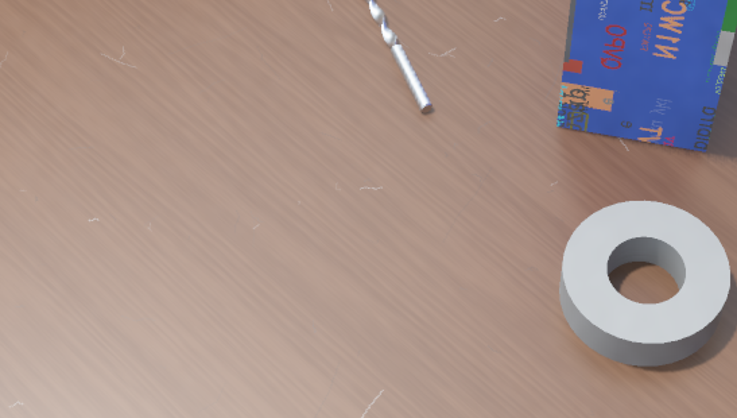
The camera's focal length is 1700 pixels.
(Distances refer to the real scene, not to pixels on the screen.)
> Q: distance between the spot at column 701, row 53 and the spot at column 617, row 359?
12.8 centimeters.
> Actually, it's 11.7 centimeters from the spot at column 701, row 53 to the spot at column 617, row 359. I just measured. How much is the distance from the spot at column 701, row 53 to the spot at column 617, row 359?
11.7 centimeters.
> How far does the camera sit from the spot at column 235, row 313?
63.8 centimeters.
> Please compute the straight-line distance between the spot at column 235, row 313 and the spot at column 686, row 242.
17.1 centimeters.
